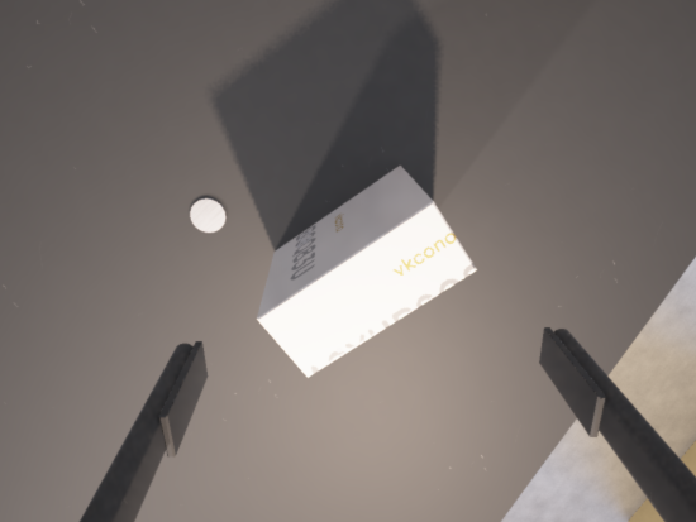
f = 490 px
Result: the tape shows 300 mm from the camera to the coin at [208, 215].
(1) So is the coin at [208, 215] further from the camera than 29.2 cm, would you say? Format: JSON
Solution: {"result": true}
